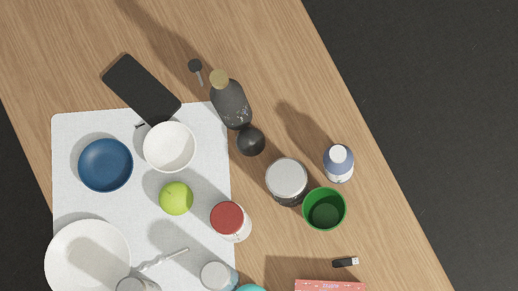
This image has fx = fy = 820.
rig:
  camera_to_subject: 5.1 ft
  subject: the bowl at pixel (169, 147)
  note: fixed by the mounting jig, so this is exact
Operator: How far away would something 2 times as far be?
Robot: 10.2 ft
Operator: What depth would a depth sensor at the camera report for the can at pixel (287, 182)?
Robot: 4.7 ft
